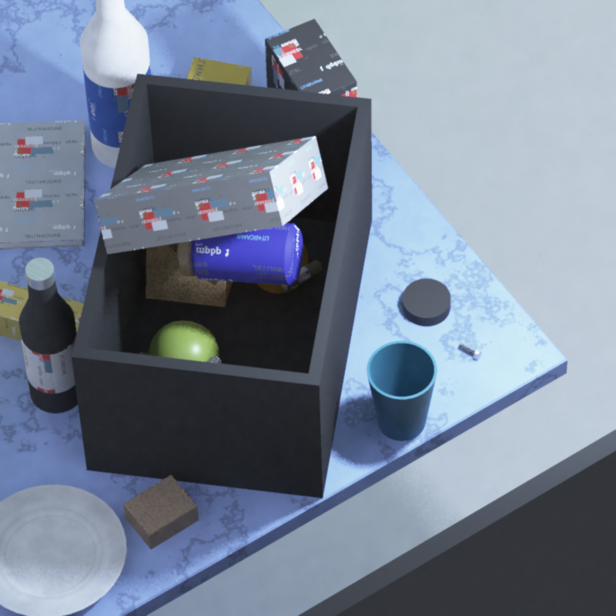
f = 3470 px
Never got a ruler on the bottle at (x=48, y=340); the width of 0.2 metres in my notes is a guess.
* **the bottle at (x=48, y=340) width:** 0.06 metres.
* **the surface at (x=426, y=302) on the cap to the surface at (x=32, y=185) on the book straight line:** 0.48 metres.
